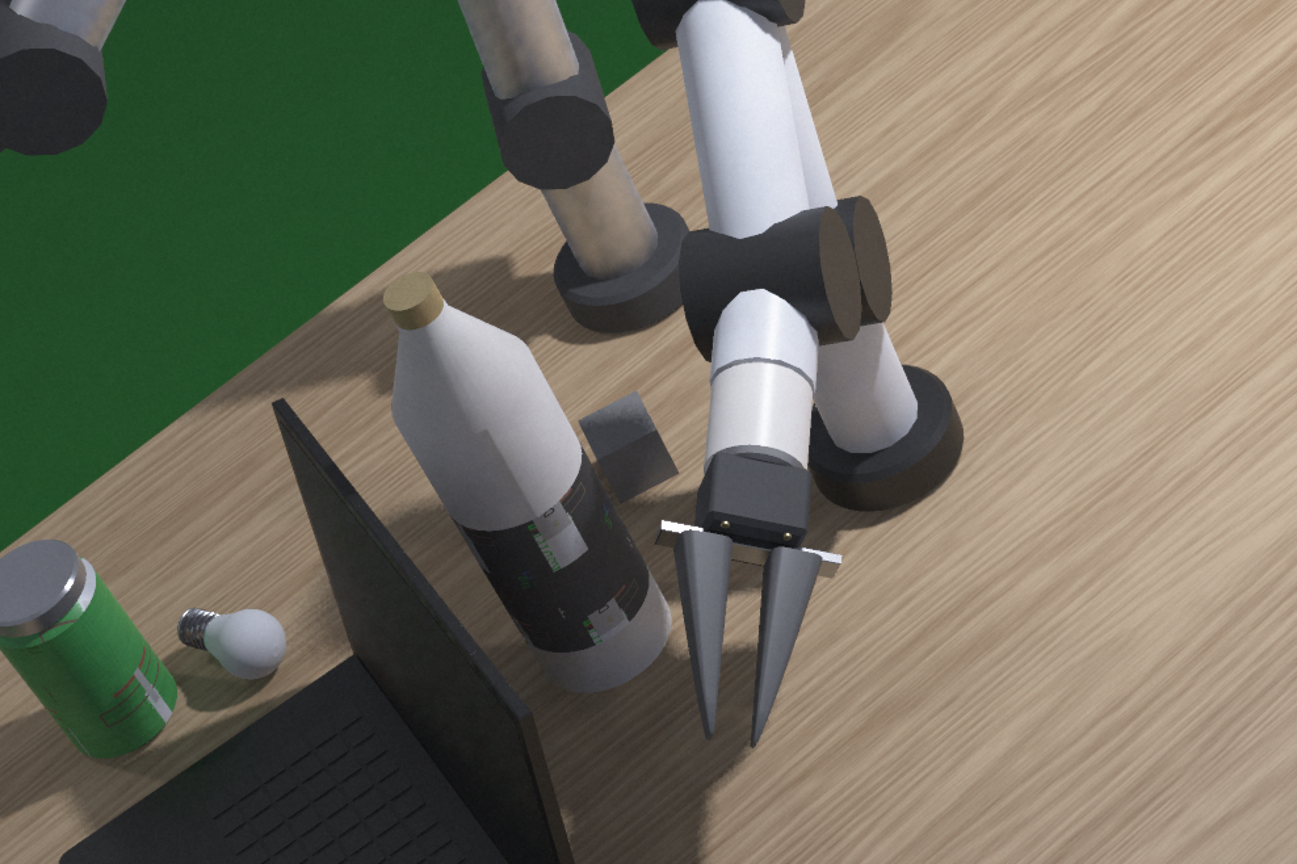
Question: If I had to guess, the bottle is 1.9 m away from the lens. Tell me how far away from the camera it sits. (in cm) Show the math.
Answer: Real span ≈ 8.6 cm
Opposite edges: (450, 516), (578, 440)
Span in the image = √((578 − 450)² + (516 − 440)²) = 149 px
Focal length ≈ 3270 px
Depth = focal length × real span / span in the image = 3270 × 8.6 / 149 = 188.7 cm
